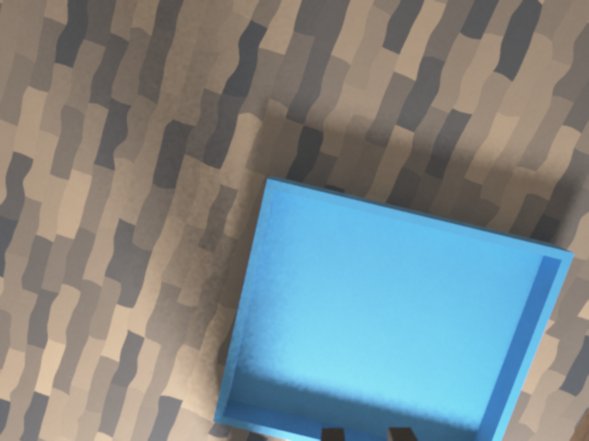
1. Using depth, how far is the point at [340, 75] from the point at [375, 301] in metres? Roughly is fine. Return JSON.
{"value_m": 0.19}
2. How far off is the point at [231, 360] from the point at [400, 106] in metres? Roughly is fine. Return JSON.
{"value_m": 0.26}
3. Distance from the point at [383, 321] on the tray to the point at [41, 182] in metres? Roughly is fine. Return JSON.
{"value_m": 0.33}
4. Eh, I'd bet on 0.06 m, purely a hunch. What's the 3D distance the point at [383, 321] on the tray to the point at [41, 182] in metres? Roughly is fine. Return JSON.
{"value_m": 0.33}
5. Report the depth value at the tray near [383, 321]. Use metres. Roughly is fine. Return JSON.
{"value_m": 0.38}
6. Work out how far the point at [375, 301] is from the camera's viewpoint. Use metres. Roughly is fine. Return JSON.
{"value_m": 0.37}
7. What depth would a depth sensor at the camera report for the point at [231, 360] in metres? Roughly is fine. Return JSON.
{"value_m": 0.36}
